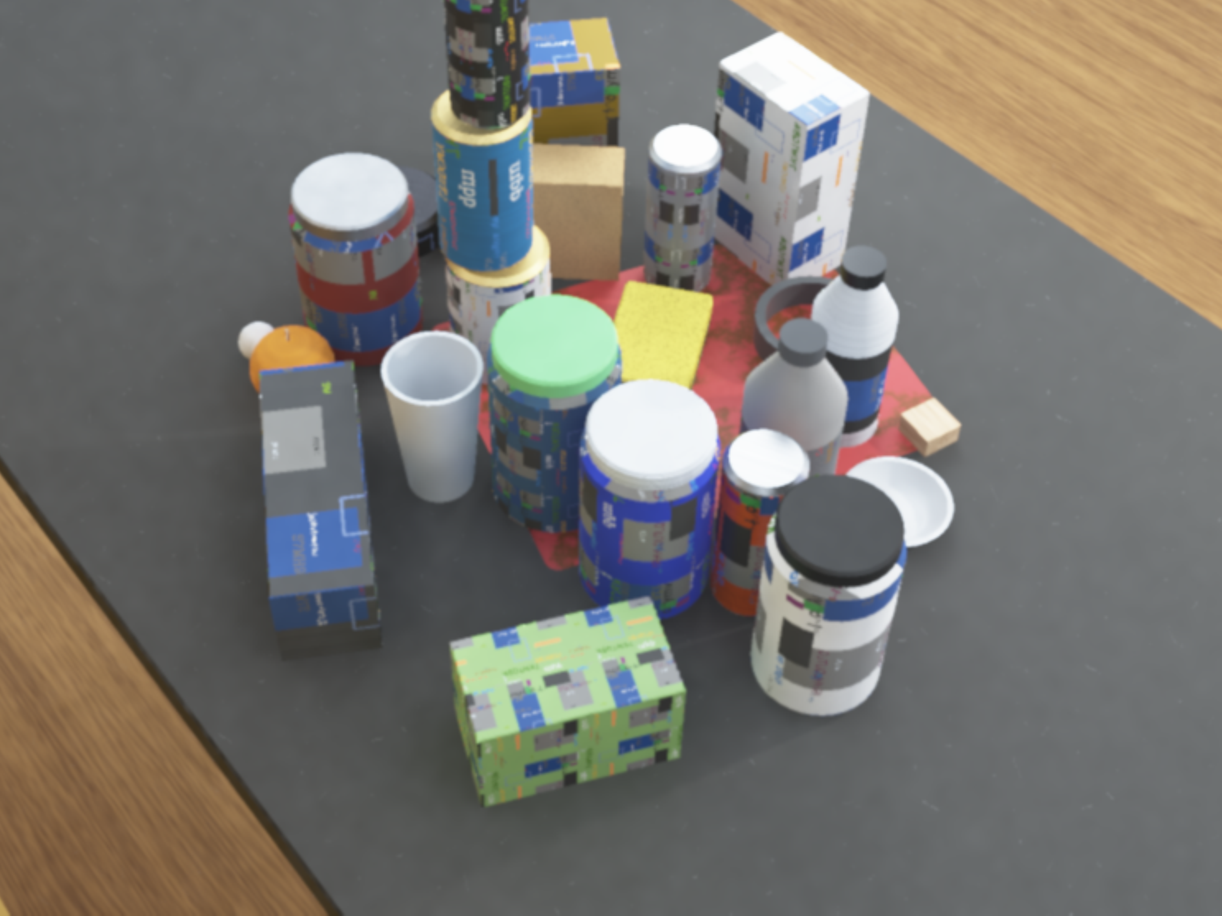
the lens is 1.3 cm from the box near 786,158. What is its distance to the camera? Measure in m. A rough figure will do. Roughly 1.26 metres. The 1.3 cm figure must have the wrong number or unit.
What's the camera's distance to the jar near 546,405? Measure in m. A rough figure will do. That's 1.08 metres.
